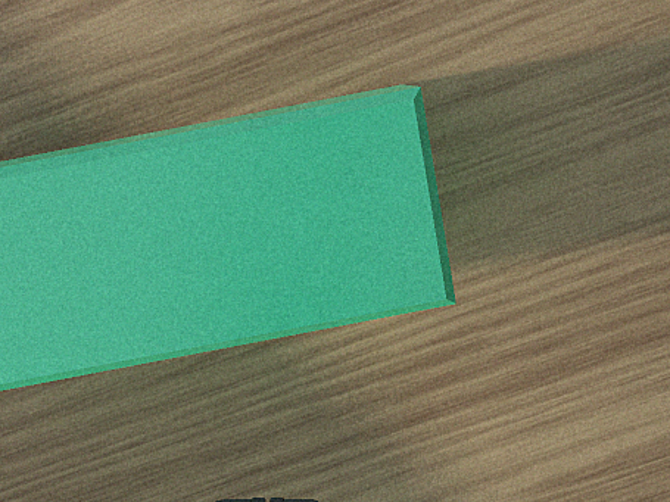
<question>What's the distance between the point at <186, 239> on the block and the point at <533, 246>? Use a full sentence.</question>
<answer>Measured in 3D, the distance from the point at <186, 239> on the block to the point at <533, 246> is 68 mm.</answer>
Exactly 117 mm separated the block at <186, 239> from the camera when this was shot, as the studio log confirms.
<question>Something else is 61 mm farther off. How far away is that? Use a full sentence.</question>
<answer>It works out to 178 mm.</answer>
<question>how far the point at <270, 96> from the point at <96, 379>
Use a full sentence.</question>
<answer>A string stretched from the point at <270, 96> to the point at <96, 379> would measure 63 mm.</answer>
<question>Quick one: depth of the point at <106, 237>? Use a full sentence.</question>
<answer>Relative to the camera, the point at <106, 237> sits at a depth of 117 mm.</answer>
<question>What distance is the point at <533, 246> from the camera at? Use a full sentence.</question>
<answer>Seen from the camera, the point at <533, 246> lies at a depth of 151 mm.</answer>
